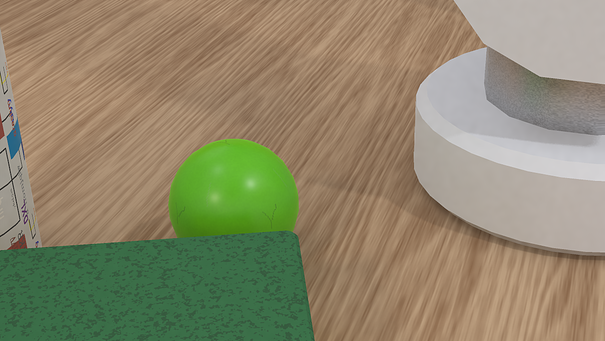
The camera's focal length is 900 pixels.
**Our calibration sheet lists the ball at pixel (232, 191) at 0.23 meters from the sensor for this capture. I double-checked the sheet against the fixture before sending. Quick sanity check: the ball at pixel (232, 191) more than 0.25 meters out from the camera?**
Nope.

